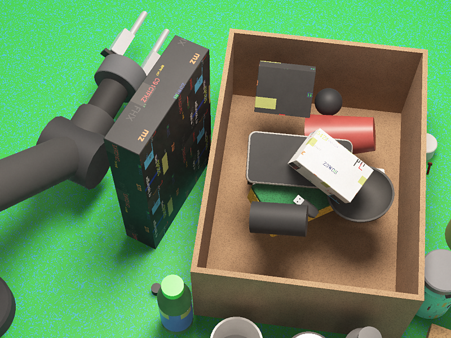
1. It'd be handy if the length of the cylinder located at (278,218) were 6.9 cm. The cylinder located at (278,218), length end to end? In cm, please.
7.8
